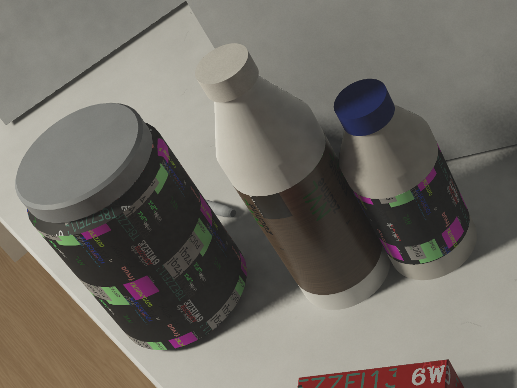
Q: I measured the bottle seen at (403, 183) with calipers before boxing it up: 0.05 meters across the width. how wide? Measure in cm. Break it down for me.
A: True span ≈ 5.0 cm, as given
There's nothing to calculate: the width is 5.0 cm.
